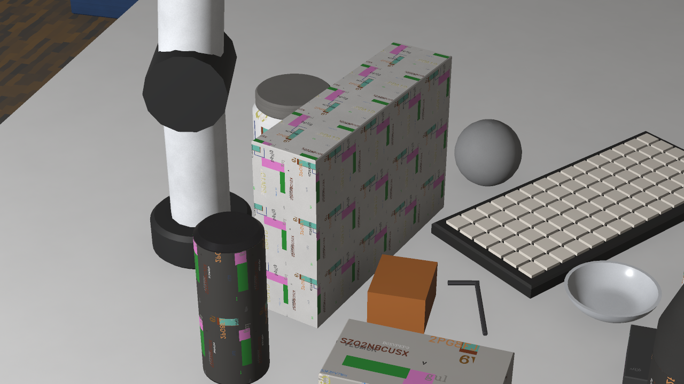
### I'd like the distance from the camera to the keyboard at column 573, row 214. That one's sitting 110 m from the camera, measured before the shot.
That 110 m doesn't fit this picture. I'd estimate 110.7 centimeters.

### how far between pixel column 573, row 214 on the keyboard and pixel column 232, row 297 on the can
roughly 38.2 centimeters

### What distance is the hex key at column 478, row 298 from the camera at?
roughly 101.6 centimeters

